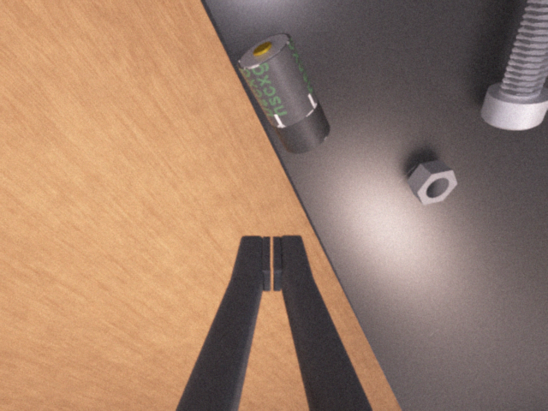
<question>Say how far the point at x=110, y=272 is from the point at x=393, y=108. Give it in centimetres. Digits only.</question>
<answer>104.5</answer>
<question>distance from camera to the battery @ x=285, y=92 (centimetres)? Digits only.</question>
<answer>14.8</answer>
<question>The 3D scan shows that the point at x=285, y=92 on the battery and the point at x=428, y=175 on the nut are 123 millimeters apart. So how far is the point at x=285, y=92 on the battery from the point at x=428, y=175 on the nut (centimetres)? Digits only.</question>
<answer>12.3</answer>
